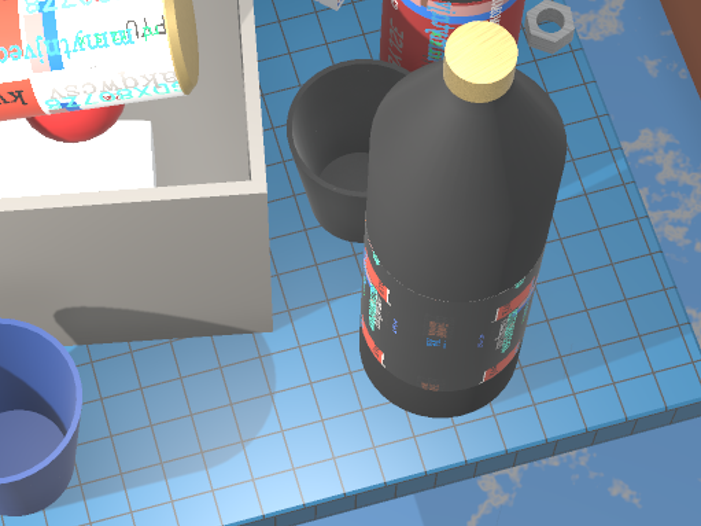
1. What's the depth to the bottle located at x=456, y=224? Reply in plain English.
The distance between the lens and the bottle located at x=456, y=224 is 36.4 inches.
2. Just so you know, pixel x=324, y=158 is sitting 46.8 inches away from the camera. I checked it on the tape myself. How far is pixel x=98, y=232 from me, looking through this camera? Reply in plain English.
The scene depth at pixel x=98, y=232 is 40.4 inches.
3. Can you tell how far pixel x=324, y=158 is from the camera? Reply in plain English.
Along the camera's viewing axis, pixel x=324, y=158 is 46.8 inches out.
